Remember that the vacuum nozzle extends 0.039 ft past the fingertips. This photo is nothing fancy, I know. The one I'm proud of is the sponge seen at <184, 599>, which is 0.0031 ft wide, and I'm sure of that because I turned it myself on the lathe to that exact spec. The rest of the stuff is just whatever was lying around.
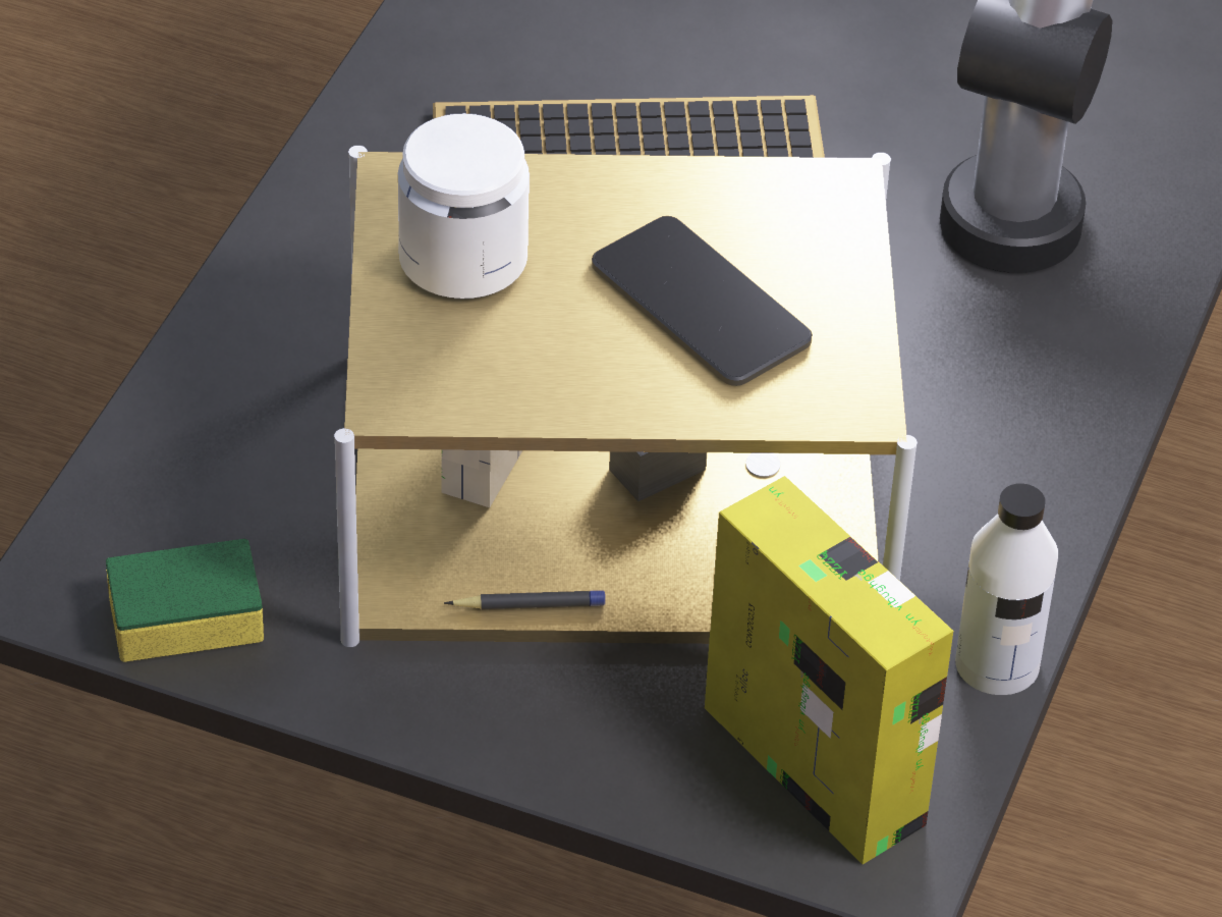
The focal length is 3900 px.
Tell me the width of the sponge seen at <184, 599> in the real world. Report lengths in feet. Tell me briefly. It looks closer to 0.3 ft, so I'd double-check that 0.0031 ft.
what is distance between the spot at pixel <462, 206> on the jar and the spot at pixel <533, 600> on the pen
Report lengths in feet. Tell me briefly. I'd say 1 ft.
